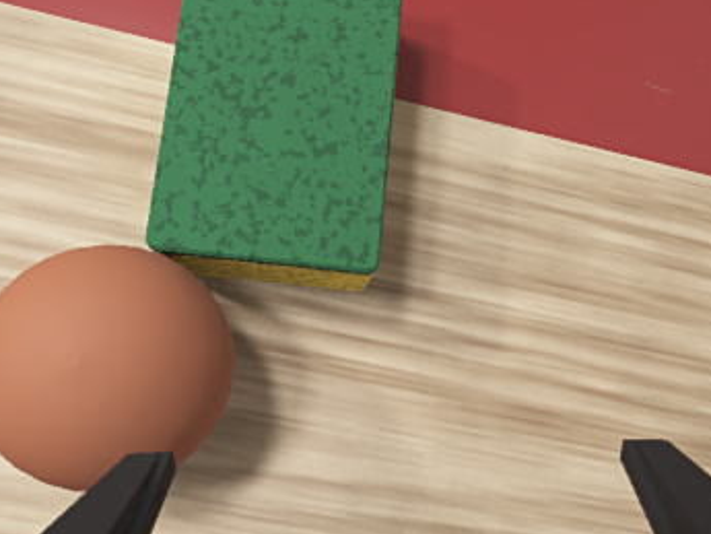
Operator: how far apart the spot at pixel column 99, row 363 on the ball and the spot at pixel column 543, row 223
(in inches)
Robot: 6 inches.
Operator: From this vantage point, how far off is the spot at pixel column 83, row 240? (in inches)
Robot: 9 inches.
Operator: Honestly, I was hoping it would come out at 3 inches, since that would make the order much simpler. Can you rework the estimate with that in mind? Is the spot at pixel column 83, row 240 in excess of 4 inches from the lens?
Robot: Yes.
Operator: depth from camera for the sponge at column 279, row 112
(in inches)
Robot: 8 inches.
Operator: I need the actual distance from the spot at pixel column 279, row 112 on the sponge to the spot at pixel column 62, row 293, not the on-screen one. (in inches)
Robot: 3 inches.
